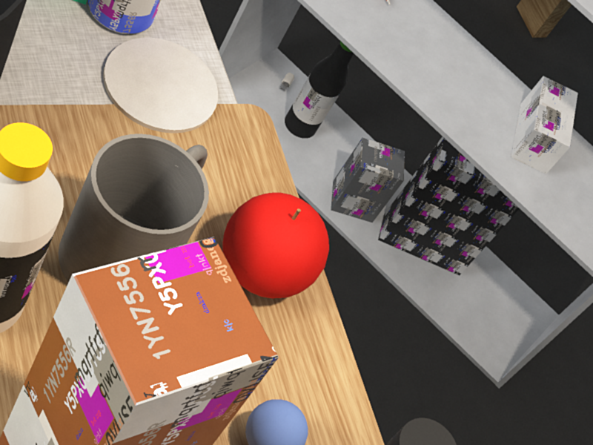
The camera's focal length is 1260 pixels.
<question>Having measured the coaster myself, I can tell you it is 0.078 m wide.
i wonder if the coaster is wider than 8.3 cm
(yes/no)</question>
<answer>no</answer>
